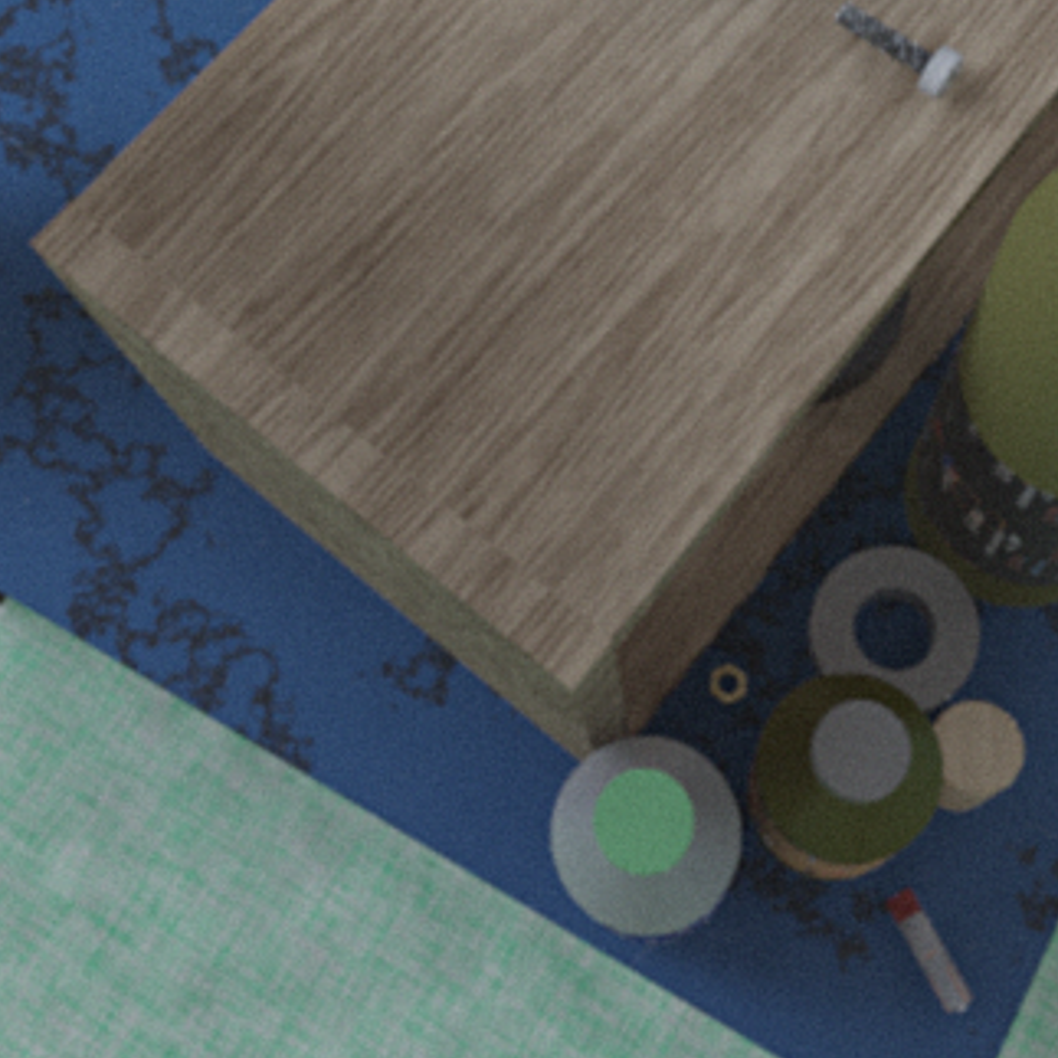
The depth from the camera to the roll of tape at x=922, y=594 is 69 centimetres.
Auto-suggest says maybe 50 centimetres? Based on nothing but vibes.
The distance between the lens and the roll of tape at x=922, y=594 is 69 centimetres.
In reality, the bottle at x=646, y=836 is 6 centimetres wide.
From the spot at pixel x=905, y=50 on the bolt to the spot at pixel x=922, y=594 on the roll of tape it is 24 centimetres.
